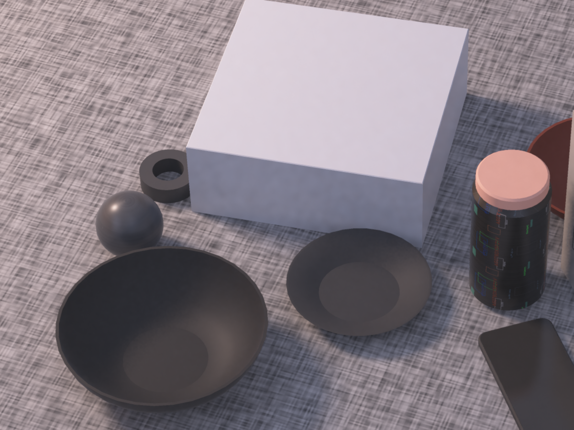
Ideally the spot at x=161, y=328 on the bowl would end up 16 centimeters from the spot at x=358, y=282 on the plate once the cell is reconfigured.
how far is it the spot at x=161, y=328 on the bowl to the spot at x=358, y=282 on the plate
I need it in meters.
0.2 m

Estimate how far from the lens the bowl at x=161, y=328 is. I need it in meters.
It's about 2.2 m away.

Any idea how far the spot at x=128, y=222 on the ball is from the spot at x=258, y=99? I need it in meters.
My estimate is 0.19 m.

